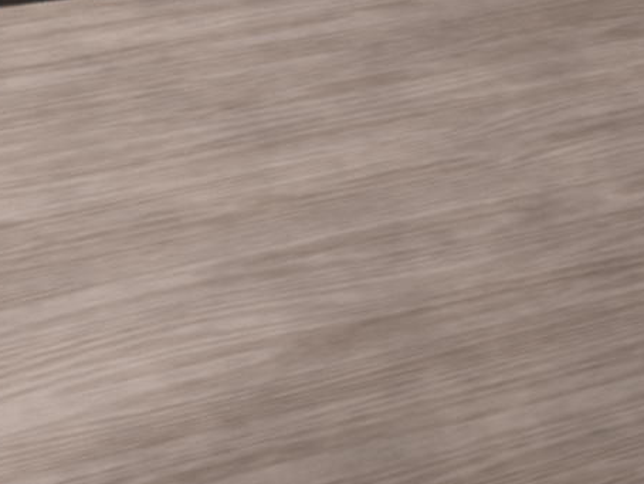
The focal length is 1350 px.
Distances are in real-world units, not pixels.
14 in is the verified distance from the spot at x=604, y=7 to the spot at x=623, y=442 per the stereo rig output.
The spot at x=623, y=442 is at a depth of 20 in.
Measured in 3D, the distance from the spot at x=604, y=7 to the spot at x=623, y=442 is 14 in.
